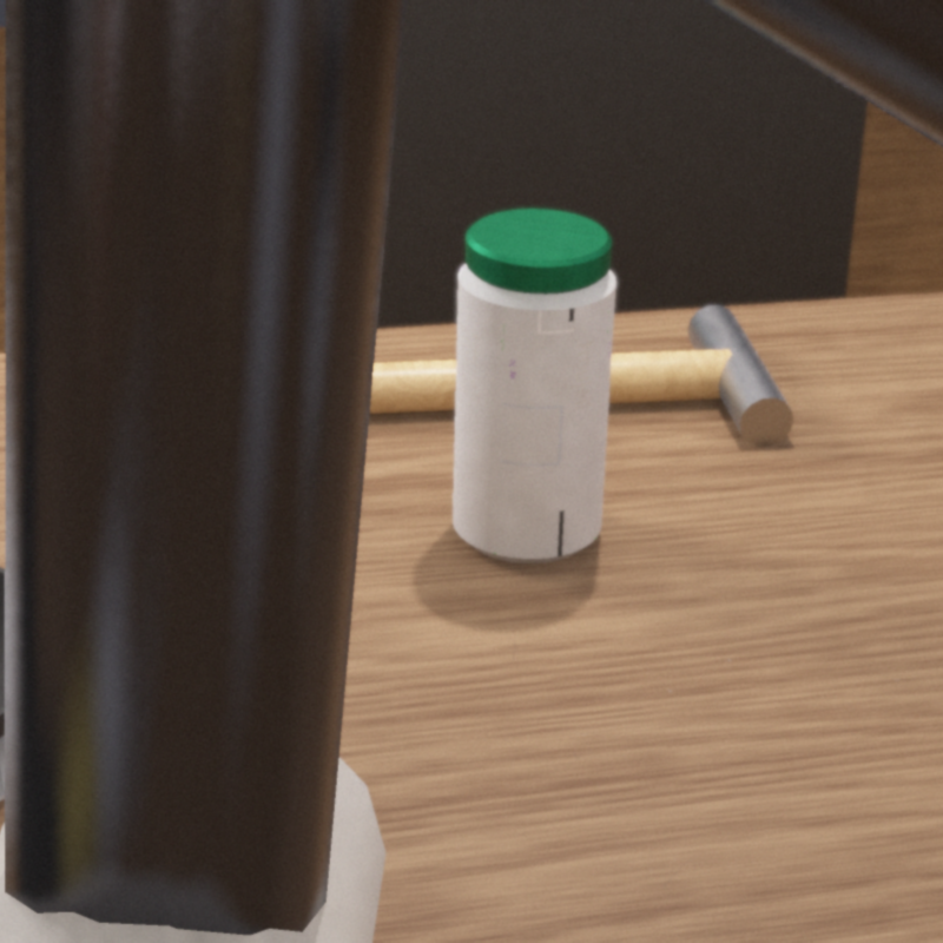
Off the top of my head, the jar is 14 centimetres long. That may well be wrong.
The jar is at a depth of 91.7 centimetres.
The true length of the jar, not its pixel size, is 15.3 centimetres.
